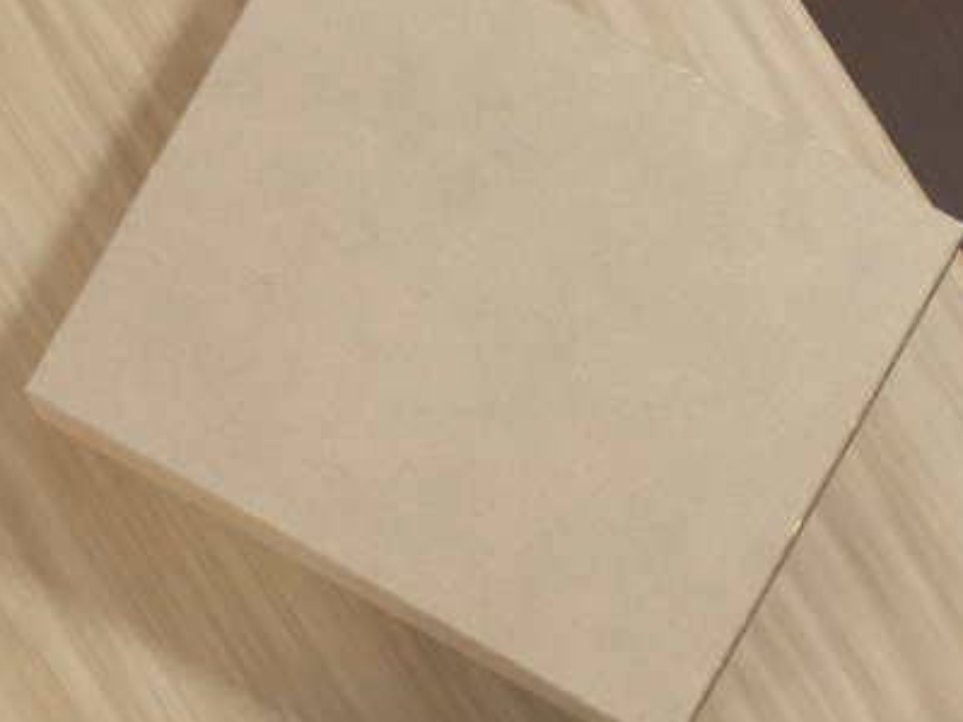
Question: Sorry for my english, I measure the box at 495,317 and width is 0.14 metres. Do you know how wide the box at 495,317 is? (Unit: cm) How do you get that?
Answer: Actual span ≈ 14.0 cm (from the question)
So the width is 14.0 cm.
